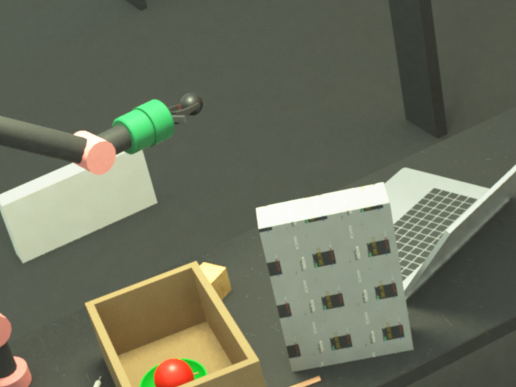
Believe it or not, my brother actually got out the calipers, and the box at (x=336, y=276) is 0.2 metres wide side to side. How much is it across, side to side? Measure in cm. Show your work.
True size = 20.0 cm (your figure)
There's nothing to calculate: the width is 20.0 cm.
